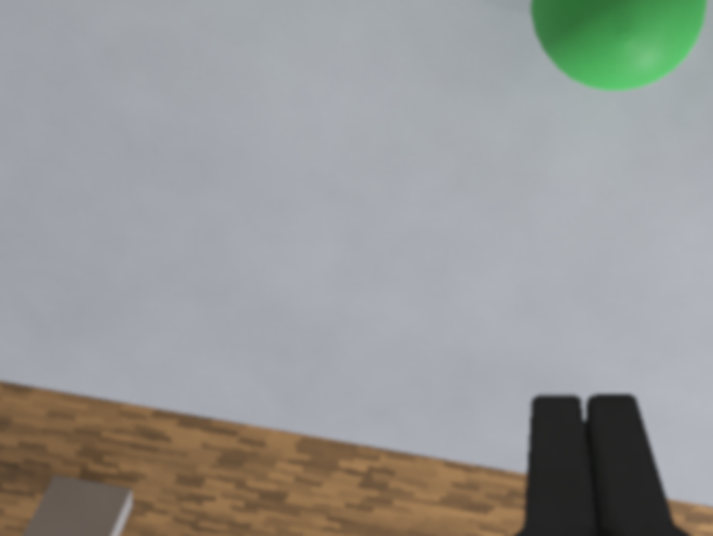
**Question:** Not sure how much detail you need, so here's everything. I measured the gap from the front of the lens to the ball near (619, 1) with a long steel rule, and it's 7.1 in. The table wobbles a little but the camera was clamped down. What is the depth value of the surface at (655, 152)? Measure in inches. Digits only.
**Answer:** 9.4

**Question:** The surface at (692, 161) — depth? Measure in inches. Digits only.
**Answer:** 9.4

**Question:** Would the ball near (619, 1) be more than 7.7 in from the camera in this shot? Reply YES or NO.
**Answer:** NO

